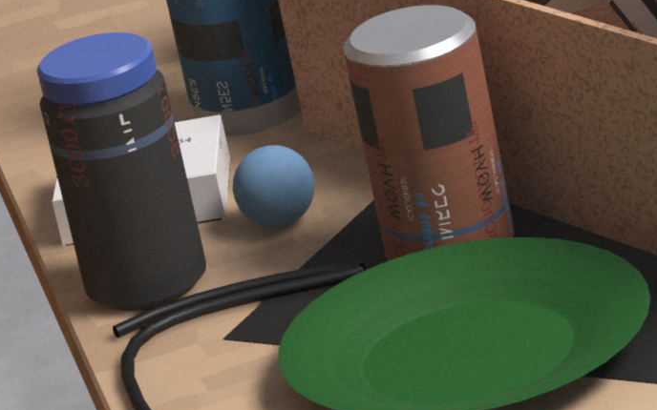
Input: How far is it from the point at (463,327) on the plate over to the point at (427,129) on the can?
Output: about 0.3 ft
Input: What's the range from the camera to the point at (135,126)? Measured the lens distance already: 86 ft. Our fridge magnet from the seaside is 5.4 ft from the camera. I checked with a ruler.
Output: I think there's been a mix-up: it looks like 6.1 ft, not 86 ft.
